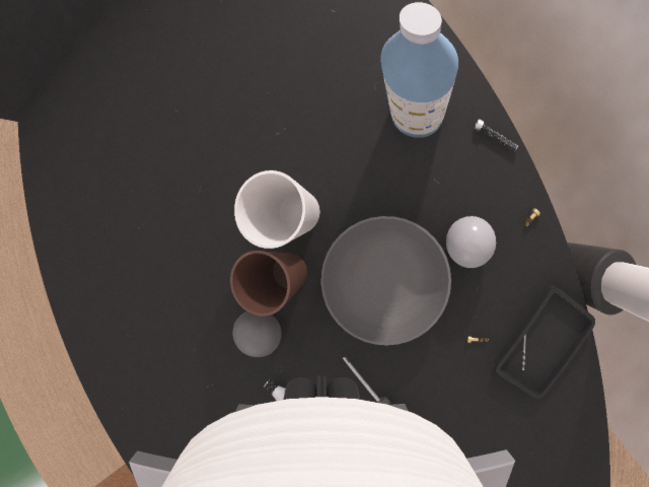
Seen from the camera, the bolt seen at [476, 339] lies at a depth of 38.7 centimetres.
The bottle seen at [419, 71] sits 23.2 centimetres from the camera.
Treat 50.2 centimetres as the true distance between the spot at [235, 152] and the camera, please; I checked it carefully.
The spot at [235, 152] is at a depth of 50.2 centimetres.
